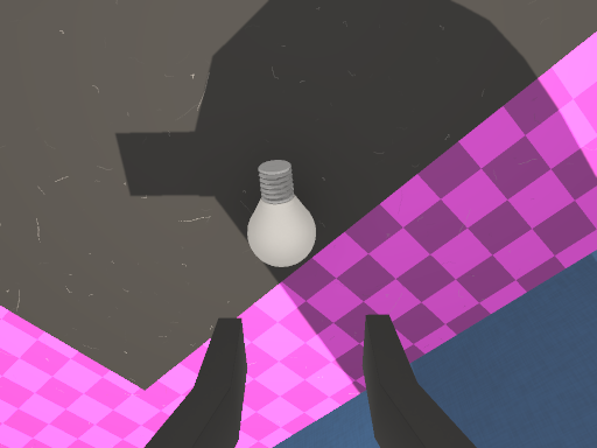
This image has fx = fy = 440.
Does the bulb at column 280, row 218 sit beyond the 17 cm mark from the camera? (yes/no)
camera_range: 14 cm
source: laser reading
no
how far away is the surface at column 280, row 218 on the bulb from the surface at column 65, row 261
9.5 cm
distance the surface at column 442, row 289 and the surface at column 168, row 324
11.7 cm
